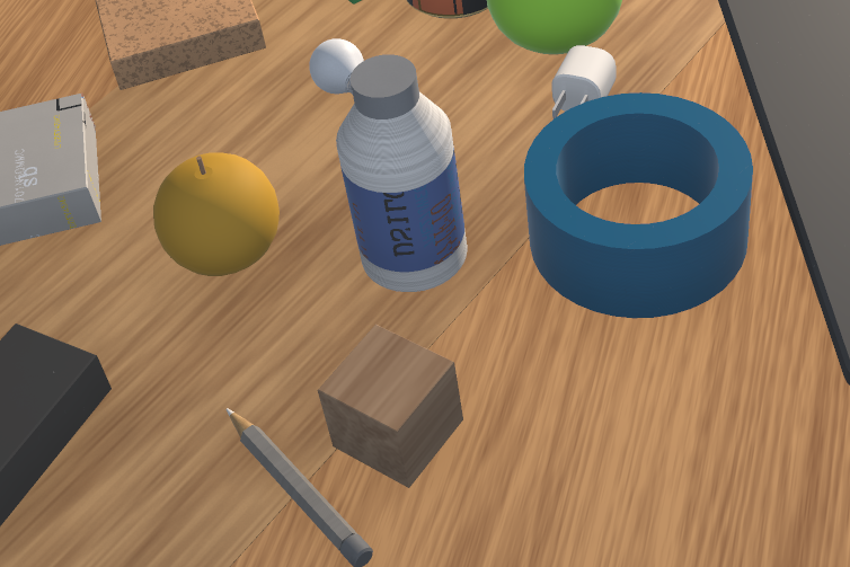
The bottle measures 5.2 cm across.
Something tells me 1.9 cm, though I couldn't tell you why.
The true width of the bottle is 5.2 cm.
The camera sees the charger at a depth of 73.9 cm.
